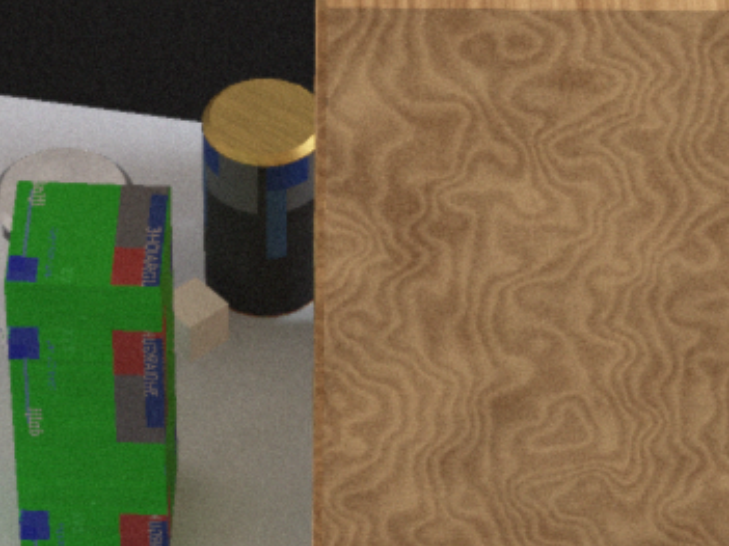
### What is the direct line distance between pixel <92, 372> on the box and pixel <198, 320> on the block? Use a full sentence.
The Euclidean distance from pixel <92, 372> on the box to pixel <198, 320> on the block measures 0.19 m.

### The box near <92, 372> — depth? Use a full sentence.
The distance from the camera to the box near <92, 372> is 2.19 m.

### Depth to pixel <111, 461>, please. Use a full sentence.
The depth at pixel <111, 461> is 2.24 m.

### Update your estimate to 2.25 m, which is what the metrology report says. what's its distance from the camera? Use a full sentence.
The camera is separated from pixel <111, 461> by 2.25 m.

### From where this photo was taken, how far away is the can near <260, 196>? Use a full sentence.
Relative to the camera, the can near <260, 196> sits at a depth of 2.36 m.

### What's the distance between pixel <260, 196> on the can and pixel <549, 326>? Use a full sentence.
Pixel <260, 196> on the can and pixel <549, 326> are 0.55 m apart.

